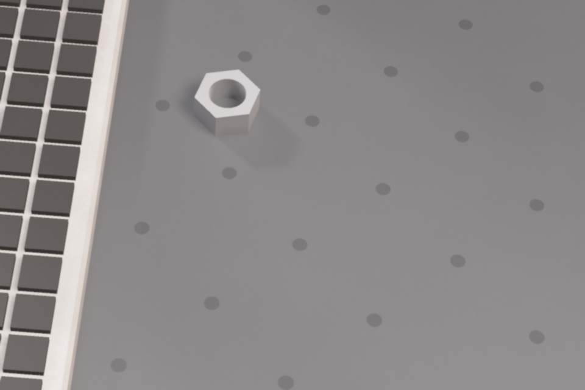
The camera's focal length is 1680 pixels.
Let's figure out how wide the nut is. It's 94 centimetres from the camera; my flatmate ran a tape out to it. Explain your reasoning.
Depth = 94.0 cm, as given
Opposite edges: (194, 106), (259, 99)
Size in pixels = √((259 - 194)² + (106 - 99)²) = 65 px
Actual size = depth · size in pixels / focal length = 94.0 · 65 / 1680 = 3.6 cm
